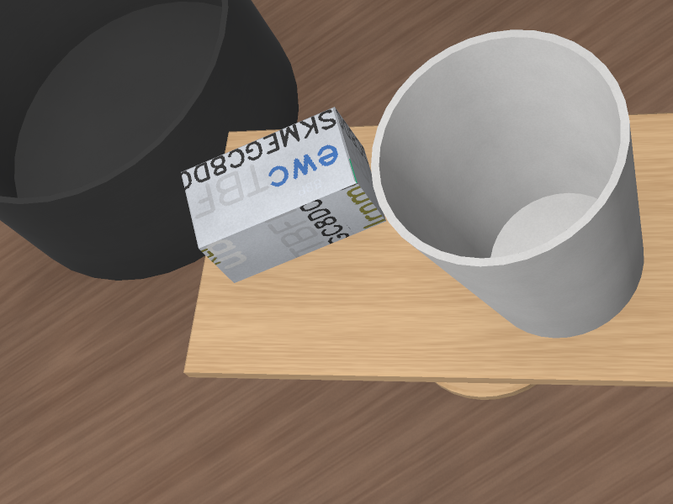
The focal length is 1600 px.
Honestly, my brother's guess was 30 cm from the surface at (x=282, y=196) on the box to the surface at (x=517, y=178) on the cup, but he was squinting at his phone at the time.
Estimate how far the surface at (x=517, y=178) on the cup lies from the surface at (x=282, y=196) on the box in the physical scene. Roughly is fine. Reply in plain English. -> Close to 10 cm.
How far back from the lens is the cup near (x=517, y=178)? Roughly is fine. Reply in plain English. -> The depth is 63 cm.
